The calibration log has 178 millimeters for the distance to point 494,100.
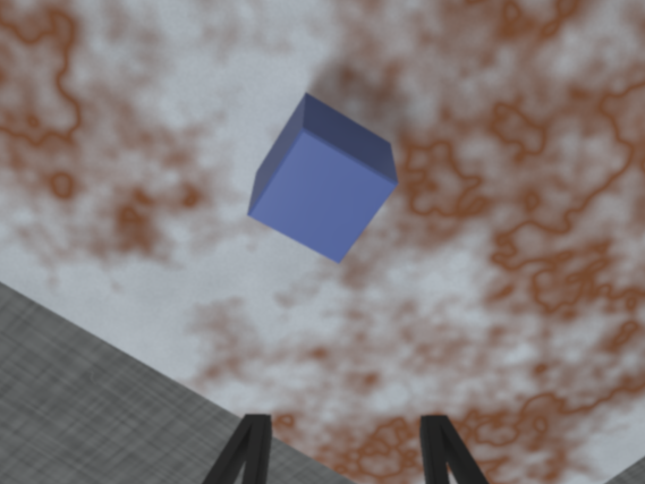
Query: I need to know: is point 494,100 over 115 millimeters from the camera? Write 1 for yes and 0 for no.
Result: 1
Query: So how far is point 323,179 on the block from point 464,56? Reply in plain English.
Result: It comes to 48 millimeters.
